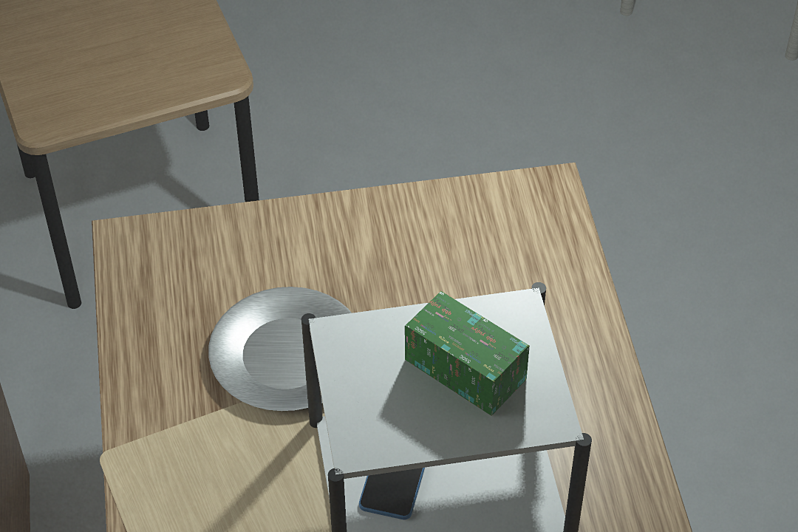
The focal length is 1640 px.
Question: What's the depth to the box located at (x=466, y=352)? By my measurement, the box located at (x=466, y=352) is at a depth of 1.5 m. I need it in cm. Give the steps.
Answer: Distance from the camera = 150.0 cm, as given
There's nothing to calculate: the depth is 150.0 cm.
